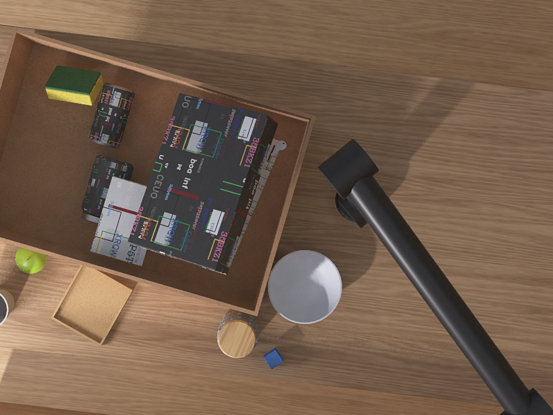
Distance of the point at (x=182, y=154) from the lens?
Approximately 2.07 metres
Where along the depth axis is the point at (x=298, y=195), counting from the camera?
Approximately 2.27 metres
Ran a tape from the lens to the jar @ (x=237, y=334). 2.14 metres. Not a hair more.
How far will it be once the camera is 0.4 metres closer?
1.74 metres
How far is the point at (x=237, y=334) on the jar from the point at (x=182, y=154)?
Approximately 0.37 metres
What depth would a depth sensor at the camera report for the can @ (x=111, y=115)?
Approximately 2.19 metres
